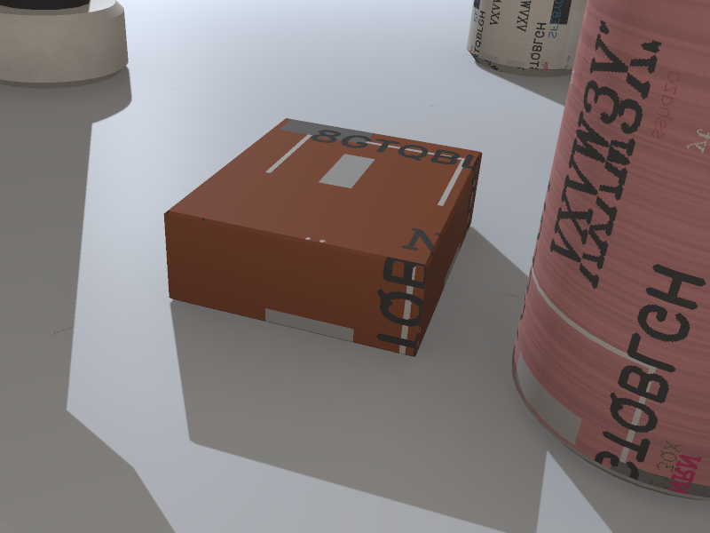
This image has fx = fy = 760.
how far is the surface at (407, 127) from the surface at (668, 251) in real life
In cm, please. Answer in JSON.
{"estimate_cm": 23.5}

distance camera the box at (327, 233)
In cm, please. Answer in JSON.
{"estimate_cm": 20}

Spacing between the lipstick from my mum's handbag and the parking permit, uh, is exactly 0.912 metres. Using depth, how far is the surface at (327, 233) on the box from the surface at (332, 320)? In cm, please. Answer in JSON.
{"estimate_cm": 2.4}

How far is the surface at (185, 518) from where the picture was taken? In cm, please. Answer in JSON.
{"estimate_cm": 15.1}

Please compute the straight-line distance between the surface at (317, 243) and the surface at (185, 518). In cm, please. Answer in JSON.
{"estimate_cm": 7.5}

